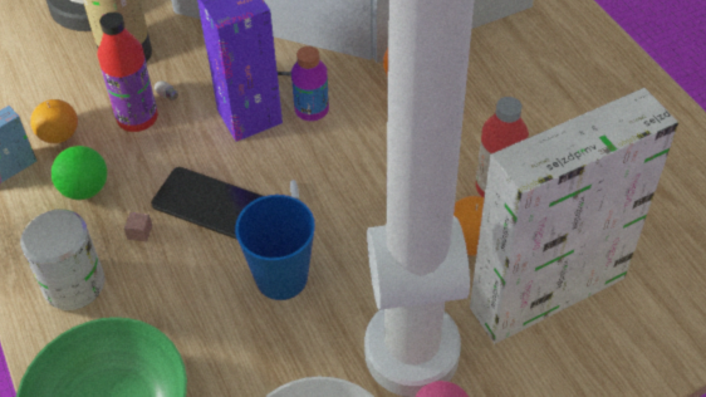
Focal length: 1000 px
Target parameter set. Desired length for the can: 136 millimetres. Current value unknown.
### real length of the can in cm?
12.4

